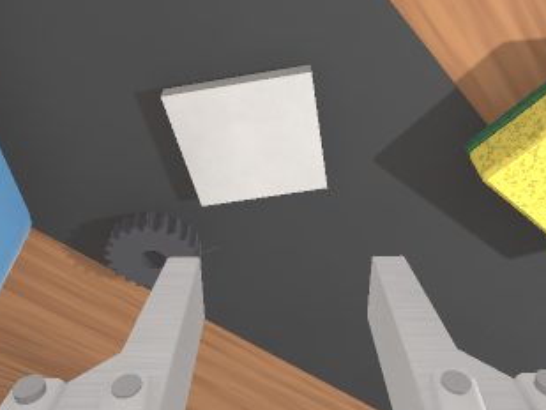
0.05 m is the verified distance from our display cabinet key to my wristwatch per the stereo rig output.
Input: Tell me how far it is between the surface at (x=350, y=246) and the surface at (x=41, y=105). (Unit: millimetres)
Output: 174
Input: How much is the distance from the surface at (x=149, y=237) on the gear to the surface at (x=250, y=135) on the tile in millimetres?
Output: 81
